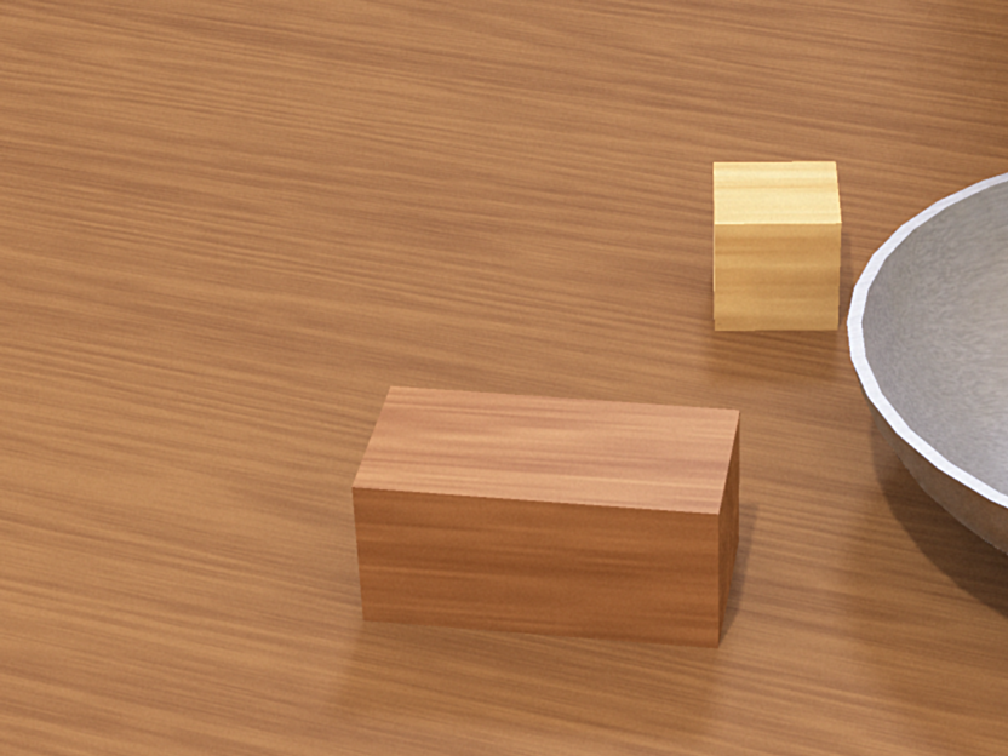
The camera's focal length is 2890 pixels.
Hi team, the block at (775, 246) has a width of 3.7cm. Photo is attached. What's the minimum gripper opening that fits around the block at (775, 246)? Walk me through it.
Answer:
Real size: about 3.7 cm (as stated)
No estimate is needed, so the answer is 3.7 cm.
